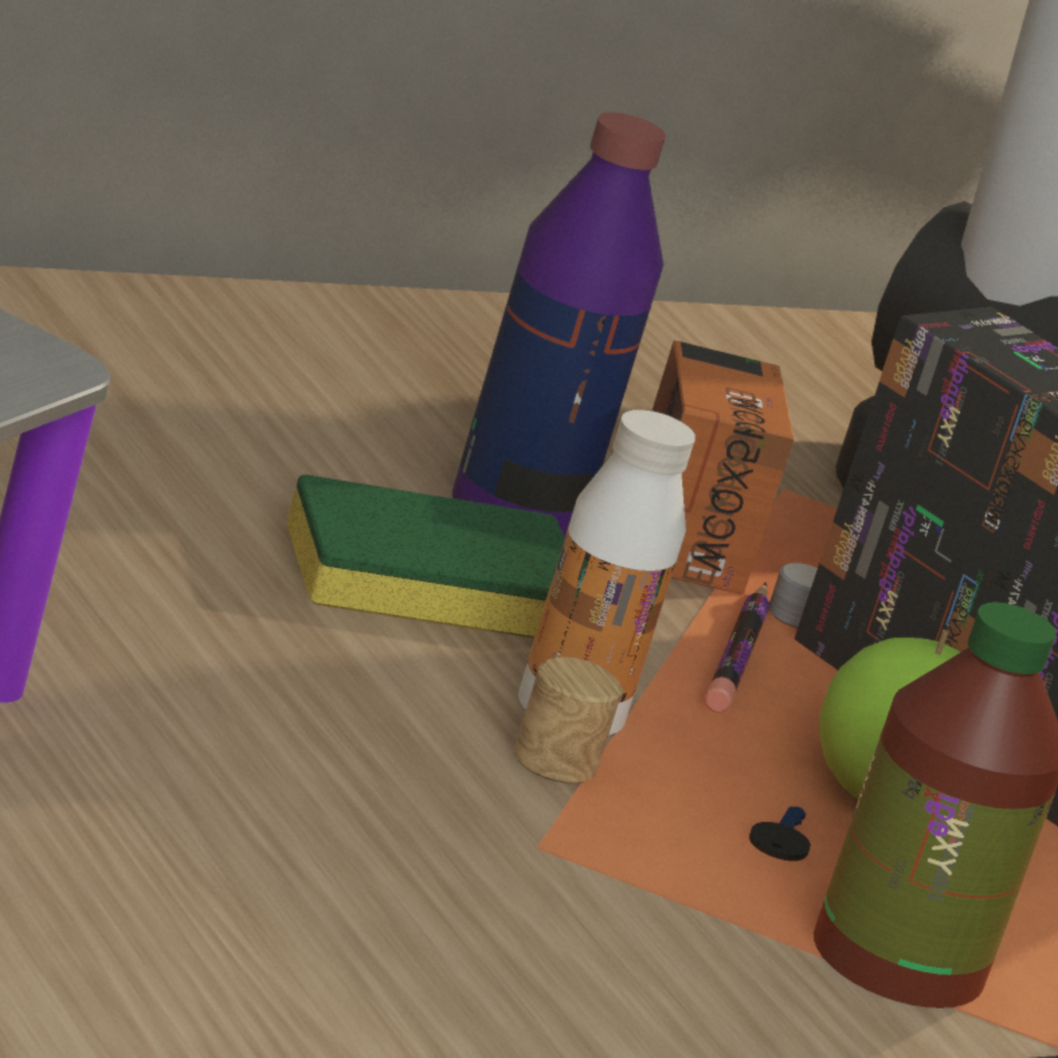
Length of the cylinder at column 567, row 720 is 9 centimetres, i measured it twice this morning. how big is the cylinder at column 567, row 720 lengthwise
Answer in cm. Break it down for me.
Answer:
Real size ≈ 9.0 cm (from the question)
There's nothing to calculate: the length is 9.0 cm.
